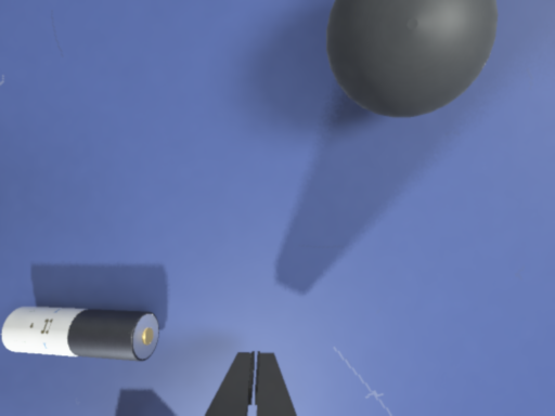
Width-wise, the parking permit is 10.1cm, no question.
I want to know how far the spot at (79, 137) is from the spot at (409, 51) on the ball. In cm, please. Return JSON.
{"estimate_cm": 13.6}

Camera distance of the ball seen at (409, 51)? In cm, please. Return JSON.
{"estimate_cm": 8.7}

